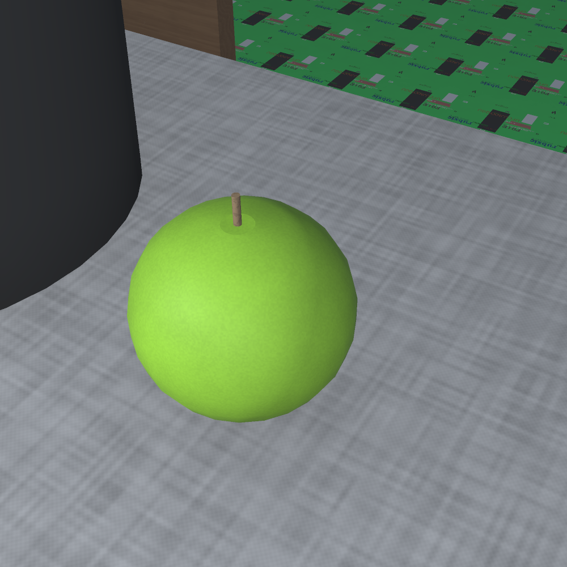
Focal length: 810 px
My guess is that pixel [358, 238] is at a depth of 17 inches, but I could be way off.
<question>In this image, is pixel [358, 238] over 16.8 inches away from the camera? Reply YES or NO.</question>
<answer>NO.</answer>
